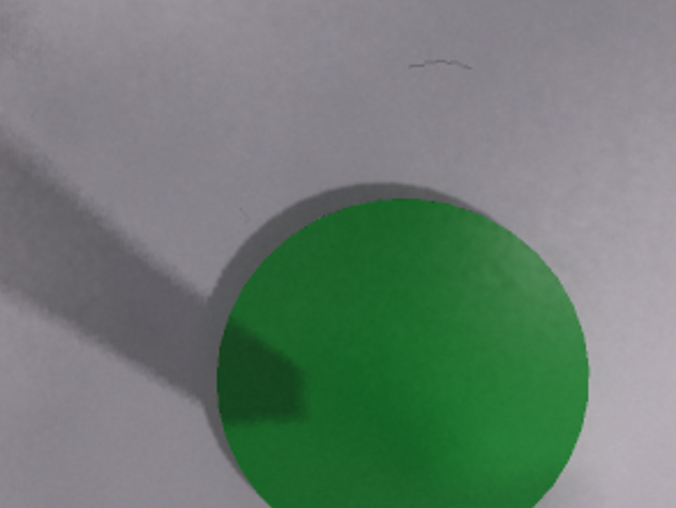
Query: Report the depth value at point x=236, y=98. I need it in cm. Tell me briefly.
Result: Looks like 19.6 cm.
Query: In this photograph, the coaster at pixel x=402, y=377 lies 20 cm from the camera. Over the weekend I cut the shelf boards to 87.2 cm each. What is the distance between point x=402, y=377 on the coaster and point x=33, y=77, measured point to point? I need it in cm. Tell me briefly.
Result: 11.4 cm
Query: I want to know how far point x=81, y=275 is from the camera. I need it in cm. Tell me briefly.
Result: 20.6 cm.
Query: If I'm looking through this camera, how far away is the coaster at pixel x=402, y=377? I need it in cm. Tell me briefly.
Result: Based on your figure, 20 cm.
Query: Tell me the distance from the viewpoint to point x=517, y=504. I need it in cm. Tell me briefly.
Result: 20.2 cm.
